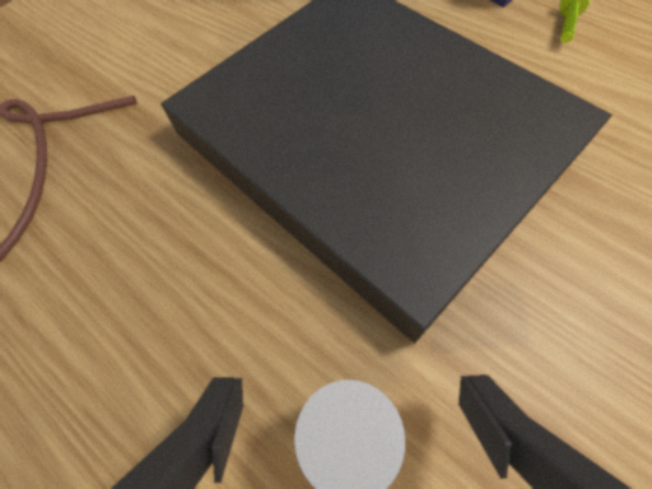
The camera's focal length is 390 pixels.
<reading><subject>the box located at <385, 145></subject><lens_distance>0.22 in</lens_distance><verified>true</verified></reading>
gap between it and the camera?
Roughly 6.3 in. The 0.22 in figure must have the wrong number or unit.
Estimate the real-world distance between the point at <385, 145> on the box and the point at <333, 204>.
Roughly 1.4 in.
